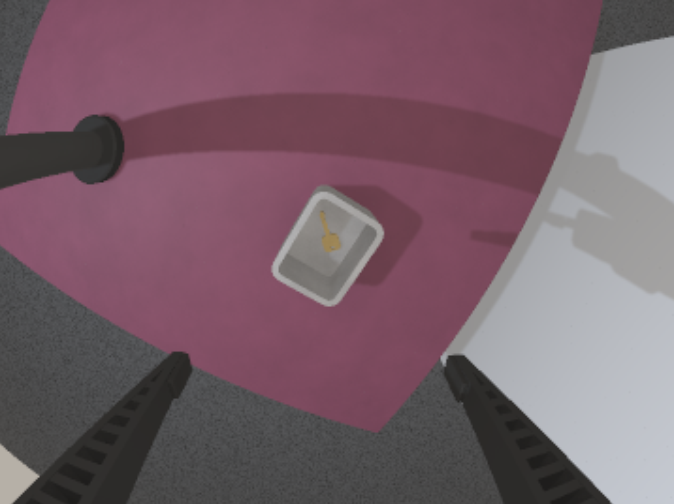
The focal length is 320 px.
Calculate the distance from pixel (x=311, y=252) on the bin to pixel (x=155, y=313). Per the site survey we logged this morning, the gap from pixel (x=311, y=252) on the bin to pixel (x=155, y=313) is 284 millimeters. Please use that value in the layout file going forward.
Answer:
284 millimeters.
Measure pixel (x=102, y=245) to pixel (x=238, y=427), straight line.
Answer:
Around 1724 millimeters.
